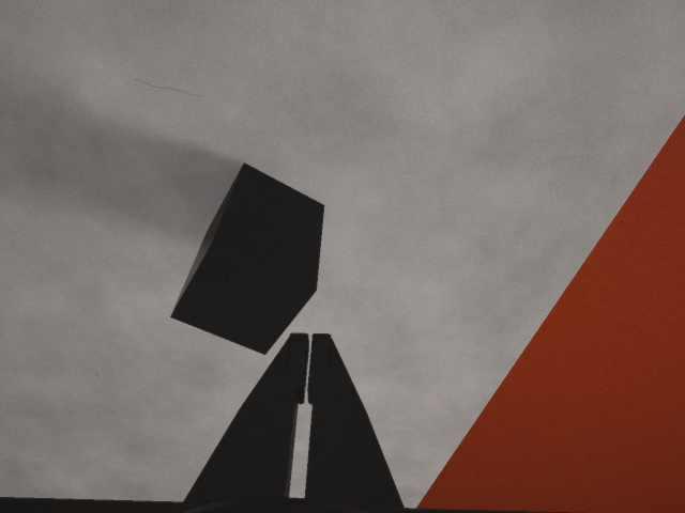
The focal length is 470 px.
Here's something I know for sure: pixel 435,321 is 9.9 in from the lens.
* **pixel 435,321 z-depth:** 9.9 in
